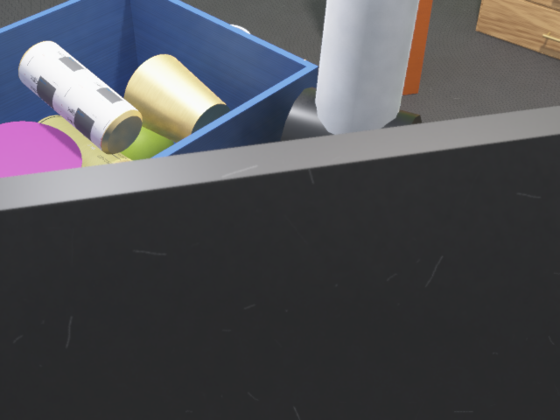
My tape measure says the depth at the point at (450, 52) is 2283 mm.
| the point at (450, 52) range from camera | 2283 mm |
